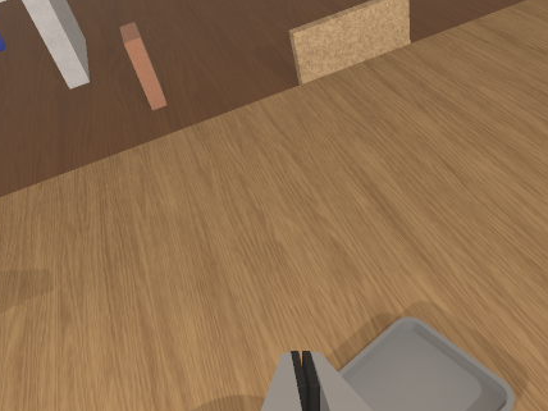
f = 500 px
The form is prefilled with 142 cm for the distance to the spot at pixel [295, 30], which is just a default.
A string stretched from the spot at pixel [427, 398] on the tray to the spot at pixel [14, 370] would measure 36 cm.
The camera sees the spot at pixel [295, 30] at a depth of 179 cm.
